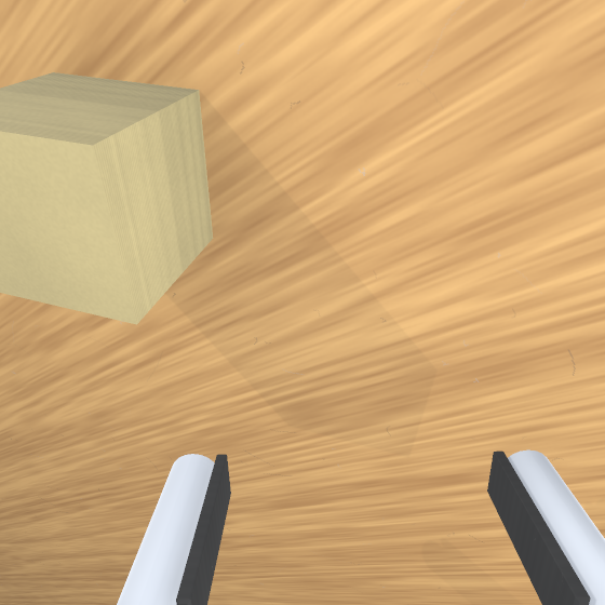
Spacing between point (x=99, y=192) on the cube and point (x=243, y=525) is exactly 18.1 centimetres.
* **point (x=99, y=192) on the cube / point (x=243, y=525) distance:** 18.1 centimetres.
